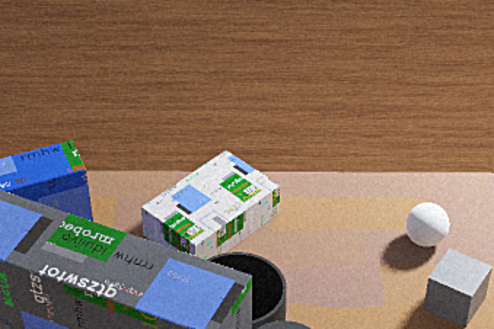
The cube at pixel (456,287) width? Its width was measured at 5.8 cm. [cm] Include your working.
True size = 5.8 cm, as given
There's nothing to calculate: the width is 5.8 cm.
